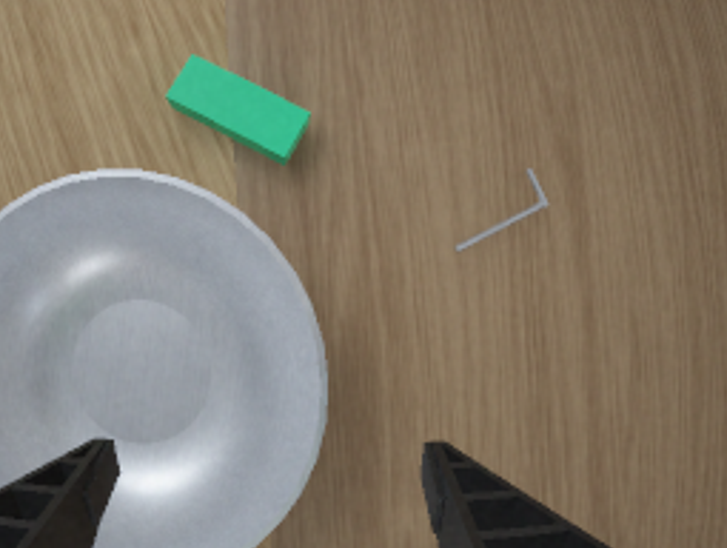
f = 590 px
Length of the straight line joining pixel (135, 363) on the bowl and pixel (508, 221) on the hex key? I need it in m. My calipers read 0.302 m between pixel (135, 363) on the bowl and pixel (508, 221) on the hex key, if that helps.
0.302
